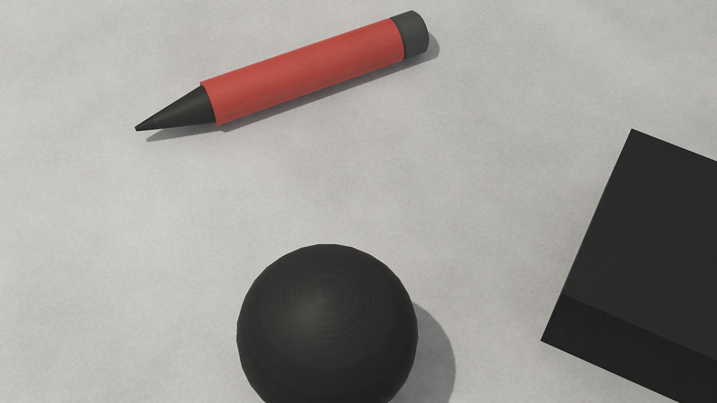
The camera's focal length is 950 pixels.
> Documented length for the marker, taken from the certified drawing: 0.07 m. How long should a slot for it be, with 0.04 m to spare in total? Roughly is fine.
0.11 m
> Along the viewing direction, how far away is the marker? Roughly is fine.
0.21 m
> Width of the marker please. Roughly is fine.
0.01 m
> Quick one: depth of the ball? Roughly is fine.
0.15 m
